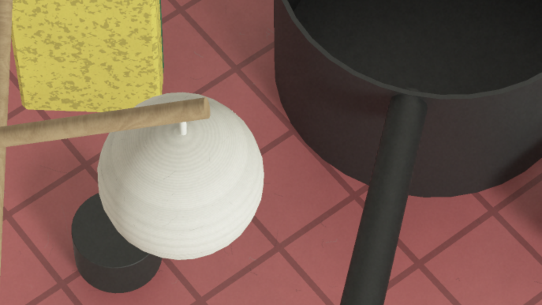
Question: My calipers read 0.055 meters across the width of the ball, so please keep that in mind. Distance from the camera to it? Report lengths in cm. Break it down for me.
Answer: Physical span ≈ 5.5 cm (as stated)
Edge pixels: (125, 237), (238, 117)
Apparent span = √((238 - 125)² + (237 - 117)²) = 165 px
Focal length ≈ 1870 px
Depth = focal length · physical span / apparent span = 1870 · 5.5 / 165 = 62.3 cm
